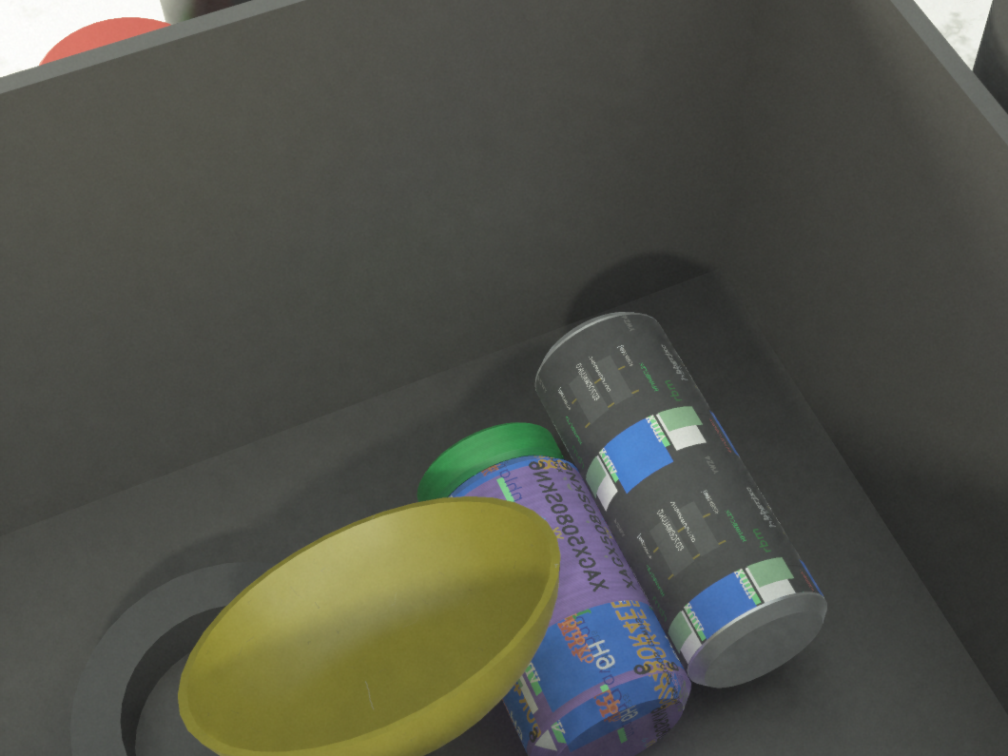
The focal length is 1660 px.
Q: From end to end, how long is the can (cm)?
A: 13.9
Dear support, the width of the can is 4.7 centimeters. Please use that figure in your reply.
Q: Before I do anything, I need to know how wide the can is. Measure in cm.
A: 4.7
